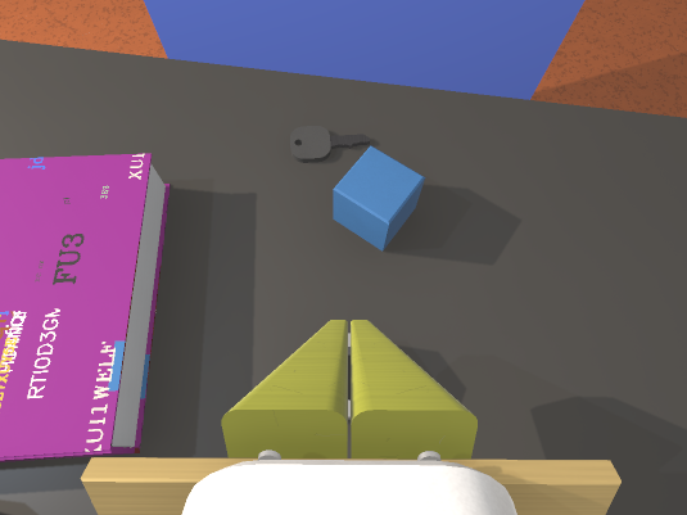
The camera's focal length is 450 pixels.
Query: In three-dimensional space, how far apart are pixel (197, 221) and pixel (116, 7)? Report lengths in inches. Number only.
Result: 55.8
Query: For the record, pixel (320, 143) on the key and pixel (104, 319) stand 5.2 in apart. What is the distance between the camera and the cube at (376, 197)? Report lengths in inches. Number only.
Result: 7.7
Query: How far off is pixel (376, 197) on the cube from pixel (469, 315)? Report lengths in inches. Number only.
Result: 2.7
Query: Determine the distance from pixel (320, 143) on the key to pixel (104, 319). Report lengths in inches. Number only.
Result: 5.2
